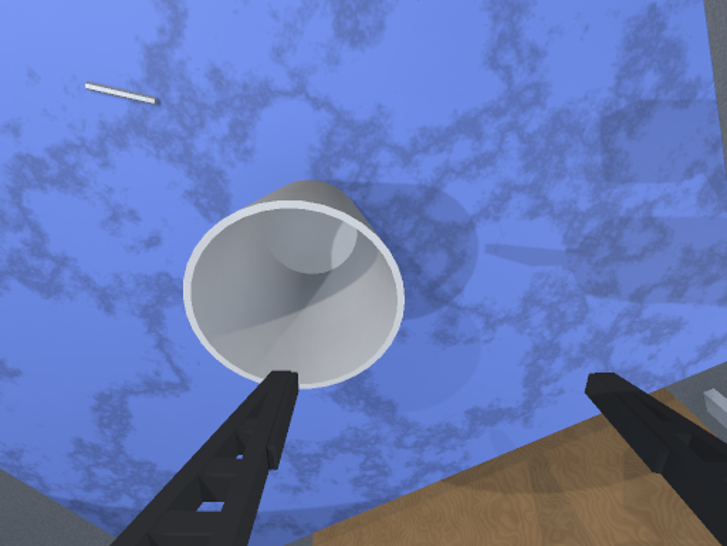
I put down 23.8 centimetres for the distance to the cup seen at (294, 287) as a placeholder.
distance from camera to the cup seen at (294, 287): 23.4 centimetres
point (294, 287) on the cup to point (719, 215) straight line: 28.4 centimetres
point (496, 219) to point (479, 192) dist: 2.2 centimetres
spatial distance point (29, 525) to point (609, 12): 215.6 centimetres
